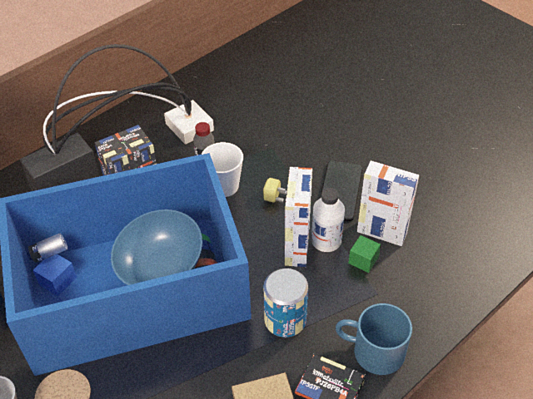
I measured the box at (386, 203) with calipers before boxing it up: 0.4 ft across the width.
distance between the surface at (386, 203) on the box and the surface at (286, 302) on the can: 1.2 ft.
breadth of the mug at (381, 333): 0.5 ft.
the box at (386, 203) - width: 0.4 ft.
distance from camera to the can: 5.2 ft.
